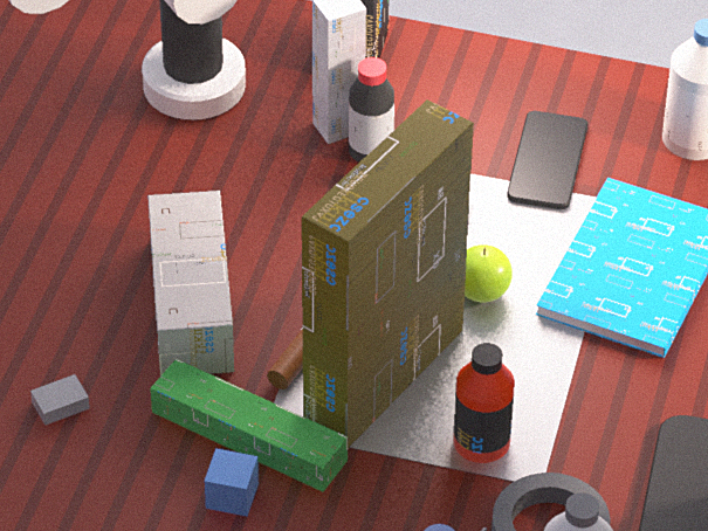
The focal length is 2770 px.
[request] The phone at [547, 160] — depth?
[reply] It's 300 cm away.
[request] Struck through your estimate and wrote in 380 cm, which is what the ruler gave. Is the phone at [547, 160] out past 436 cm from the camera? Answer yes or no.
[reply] no
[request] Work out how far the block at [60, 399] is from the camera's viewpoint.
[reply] The depth is 348 cm.
